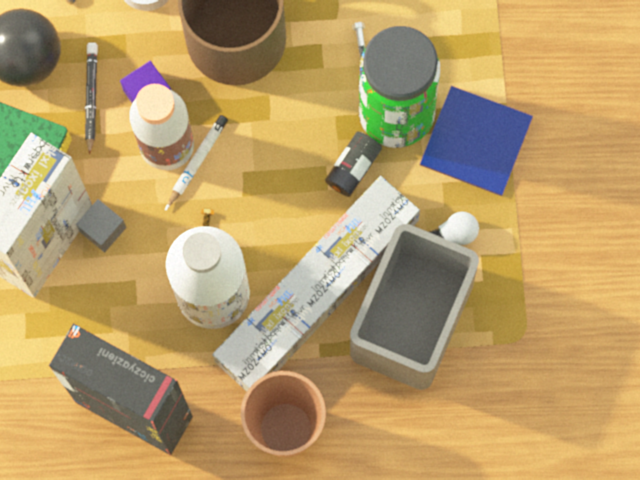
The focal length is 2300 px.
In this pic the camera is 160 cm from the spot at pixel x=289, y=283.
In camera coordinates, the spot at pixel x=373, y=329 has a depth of 162 cm.
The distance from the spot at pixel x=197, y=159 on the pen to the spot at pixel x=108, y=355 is 23 cm.
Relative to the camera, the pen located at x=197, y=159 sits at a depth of 165 cm.
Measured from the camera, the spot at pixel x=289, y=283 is 160 cm away.
